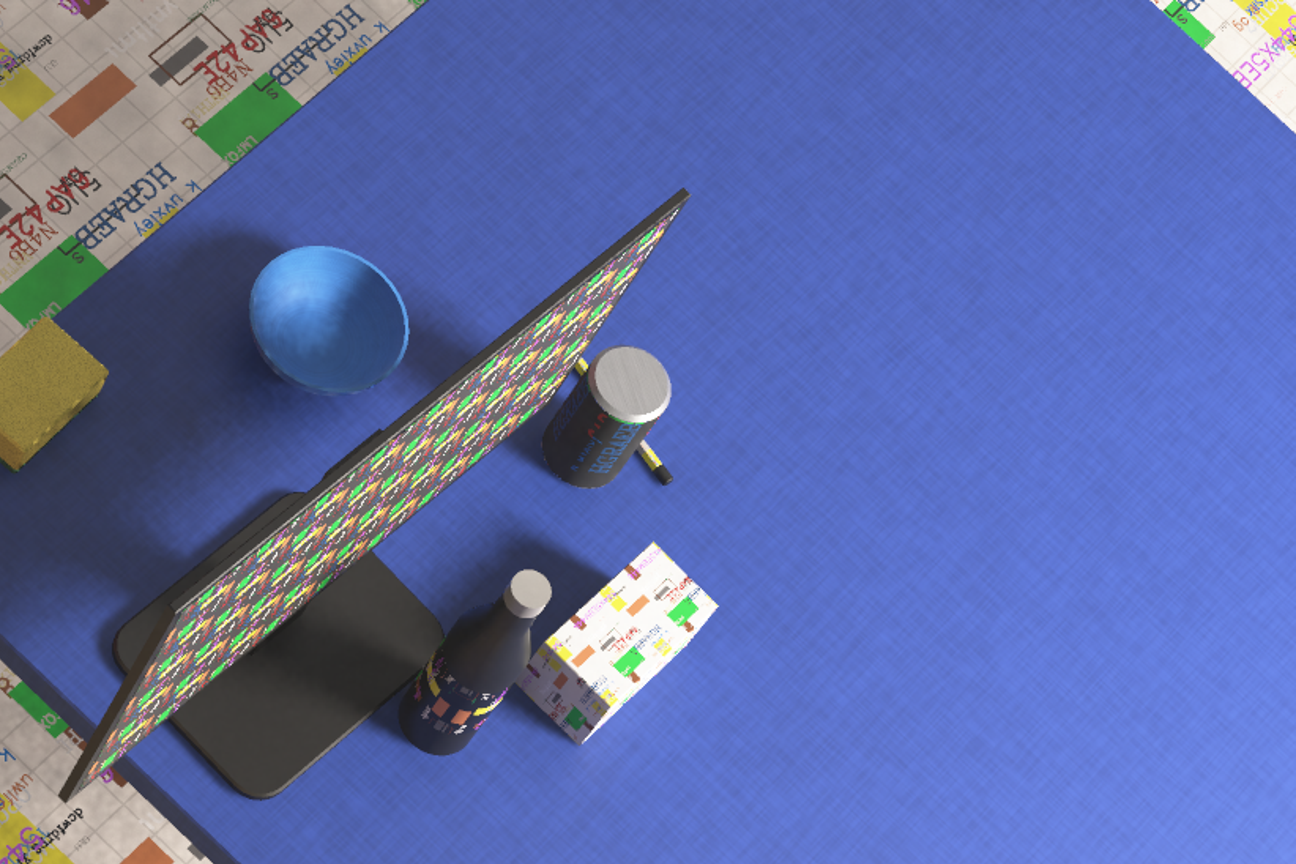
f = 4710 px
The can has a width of 0.06 meters.
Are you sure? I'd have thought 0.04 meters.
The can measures 0.06 meters across.
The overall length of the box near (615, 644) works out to 0.15 meters.
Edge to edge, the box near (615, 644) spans 0.07 meters.
